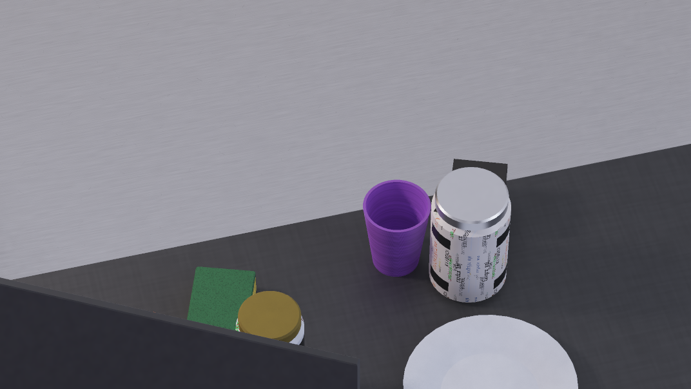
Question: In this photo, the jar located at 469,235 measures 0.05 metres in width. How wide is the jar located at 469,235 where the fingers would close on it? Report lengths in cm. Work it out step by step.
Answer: Real size = 5.0 cm (as stated)
No estimate is needed, so the answer is 5.0 cm.
